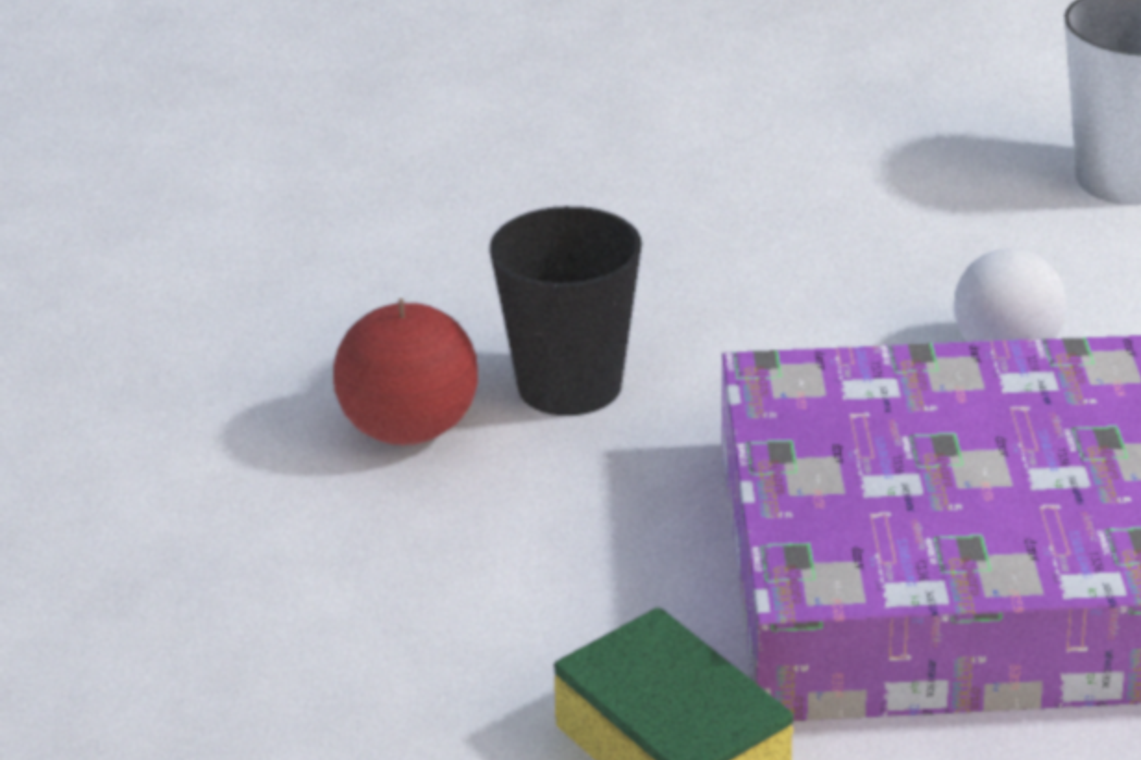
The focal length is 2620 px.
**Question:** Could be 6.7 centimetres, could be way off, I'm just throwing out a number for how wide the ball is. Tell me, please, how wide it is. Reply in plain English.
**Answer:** About 5.4 centimetres across.

